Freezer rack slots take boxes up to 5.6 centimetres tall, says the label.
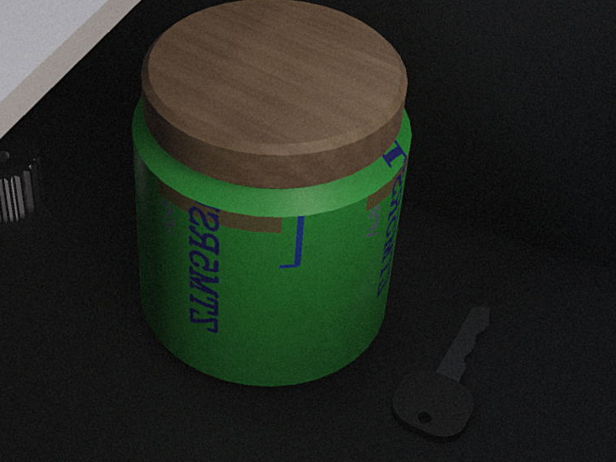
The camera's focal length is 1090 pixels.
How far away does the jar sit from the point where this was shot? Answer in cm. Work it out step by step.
Physical size ≈ 7.4 cm
Edge pixels: (135, 172), (399, 212)
Size in the image = √((399 − 135)² + (212 − 172)²) = 267 px
Depth = focal length × physical size ÷ size in the image = 1090 × 7.4 ÷ 267 = 30.2 cm
